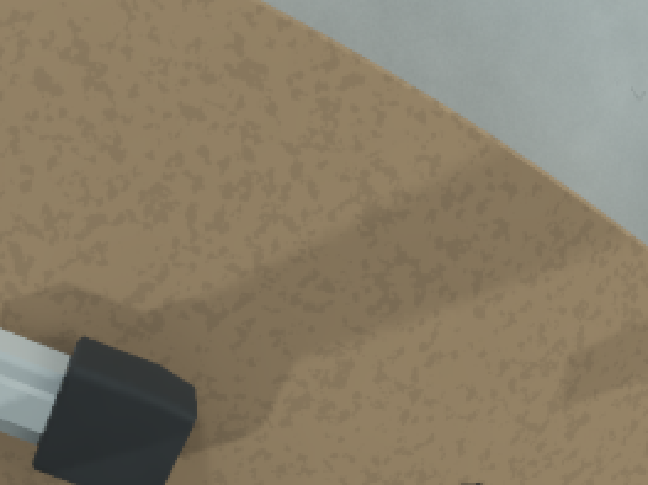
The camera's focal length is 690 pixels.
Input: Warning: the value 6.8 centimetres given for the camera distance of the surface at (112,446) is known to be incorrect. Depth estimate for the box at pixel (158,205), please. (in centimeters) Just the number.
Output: 9
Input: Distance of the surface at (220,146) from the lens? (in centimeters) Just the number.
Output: 9
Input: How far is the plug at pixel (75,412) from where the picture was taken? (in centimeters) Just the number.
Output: 8.1
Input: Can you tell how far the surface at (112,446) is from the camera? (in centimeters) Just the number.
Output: 8.4
